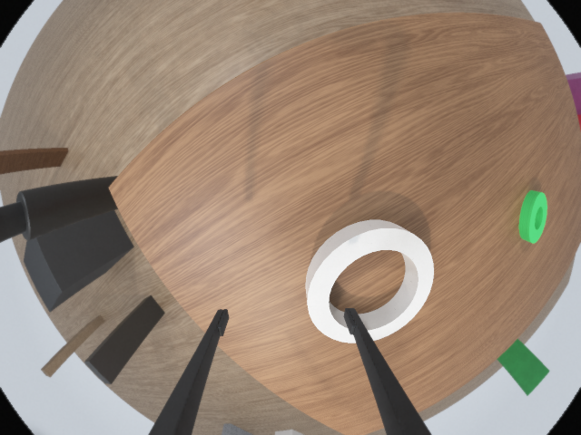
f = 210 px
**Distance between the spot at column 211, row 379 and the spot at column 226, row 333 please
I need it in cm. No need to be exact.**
About 189 centimeters.

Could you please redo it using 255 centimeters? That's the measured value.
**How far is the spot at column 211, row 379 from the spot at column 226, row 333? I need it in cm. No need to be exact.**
It comes to 255 centimeters.

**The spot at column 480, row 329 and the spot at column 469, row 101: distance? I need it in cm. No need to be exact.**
Straight line: 43 centimeters.

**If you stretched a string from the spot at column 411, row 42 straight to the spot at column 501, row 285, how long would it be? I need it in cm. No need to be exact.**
It comes to 43 centimeters.

